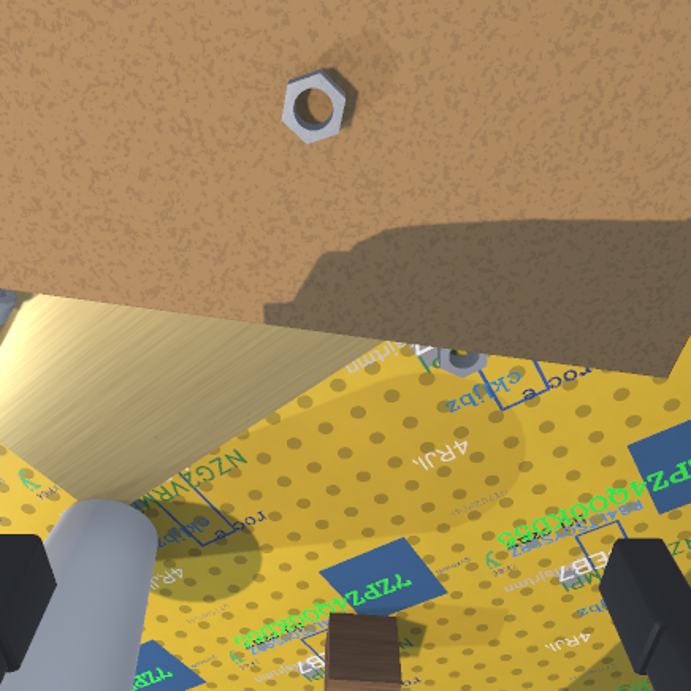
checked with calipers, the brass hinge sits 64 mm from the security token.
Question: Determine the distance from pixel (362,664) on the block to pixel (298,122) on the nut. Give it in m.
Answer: 0.293

